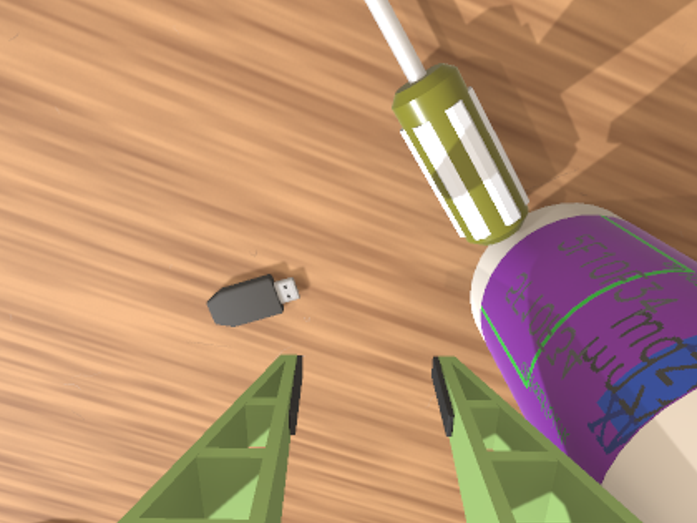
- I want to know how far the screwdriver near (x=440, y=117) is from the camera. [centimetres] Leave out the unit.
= 16
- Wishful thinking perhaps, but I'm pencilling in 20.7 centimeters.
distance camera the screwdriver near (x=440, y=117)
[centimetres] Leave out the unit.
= 16
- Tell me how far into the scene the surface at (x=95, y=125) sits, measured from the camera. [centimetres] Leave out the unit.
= 17.9
